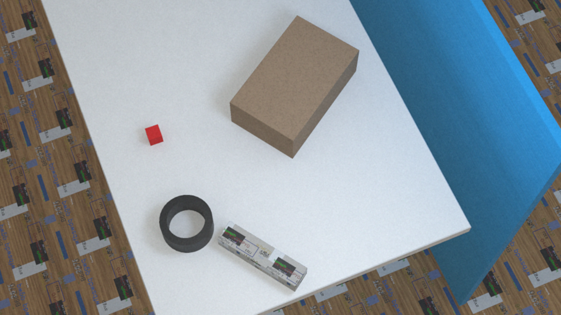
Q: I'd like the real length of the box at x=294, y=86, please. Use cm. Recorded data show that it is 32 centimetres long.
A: According to the information above, 32 centimetres.
